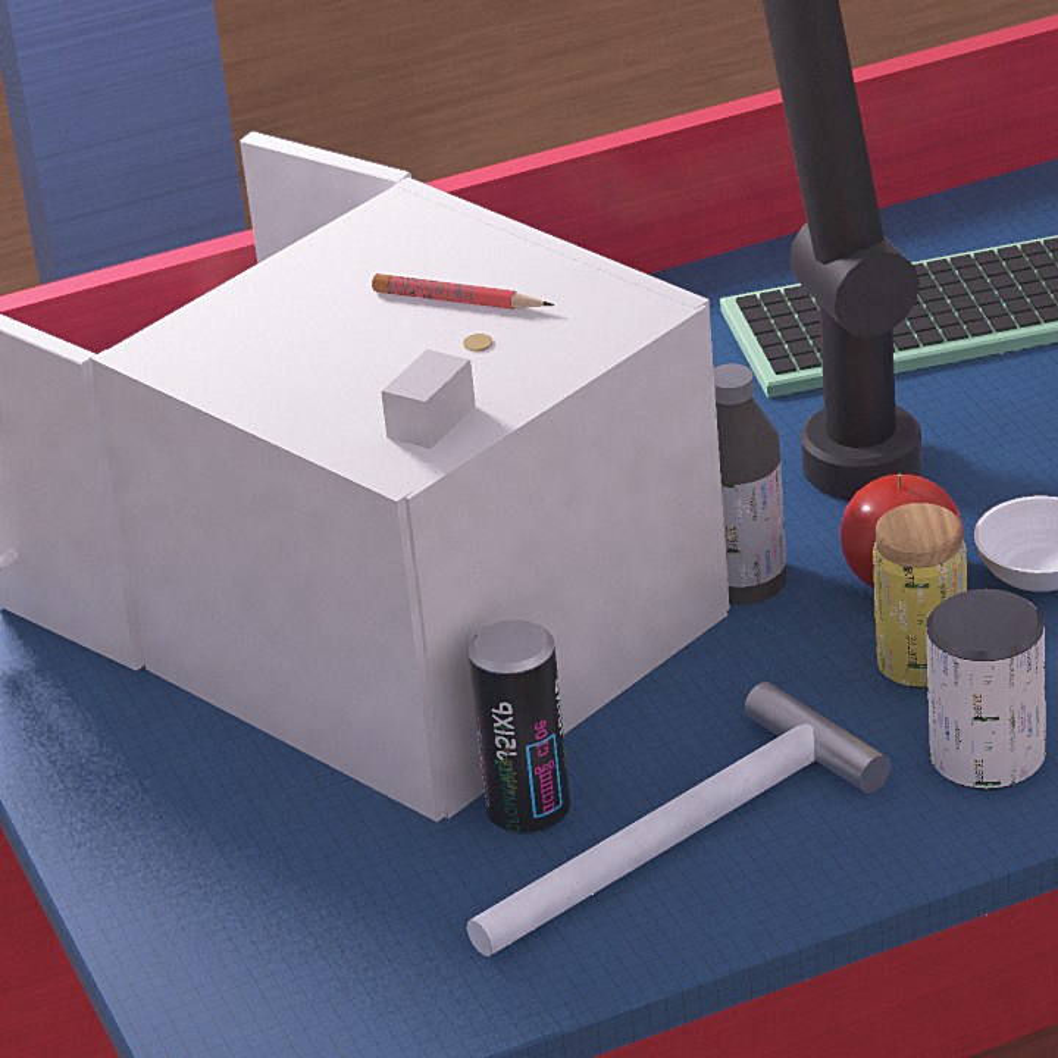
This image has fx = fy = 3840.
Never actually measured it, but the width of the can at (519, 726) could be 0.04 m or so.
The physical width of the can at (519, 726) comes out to 0.05 m.
